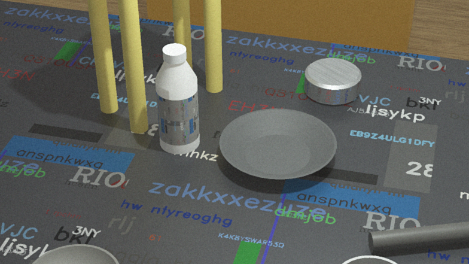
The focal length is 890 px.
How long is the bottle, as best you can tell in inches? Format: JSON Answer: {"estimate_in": 6.2}
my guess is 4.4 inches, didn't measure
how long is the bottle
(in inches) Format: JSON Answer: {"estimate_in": 6.2}
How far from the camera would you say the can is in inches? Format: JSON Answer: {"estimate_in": 51.7}
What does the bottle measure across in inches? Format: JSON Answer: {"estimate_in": 2.1}
